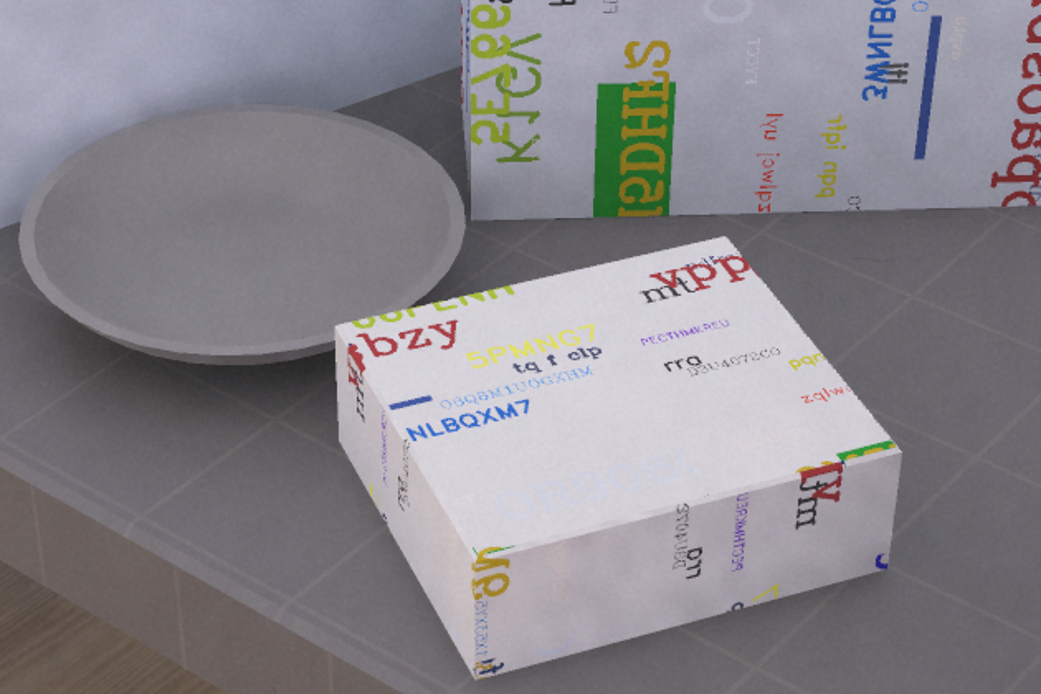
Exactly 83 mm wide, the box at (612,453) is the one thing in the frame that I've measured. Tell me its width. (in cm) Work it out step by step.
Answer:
Real span = 8.3 cm (as stated)
No estimate is needed, so the answer is 8.3 cm.
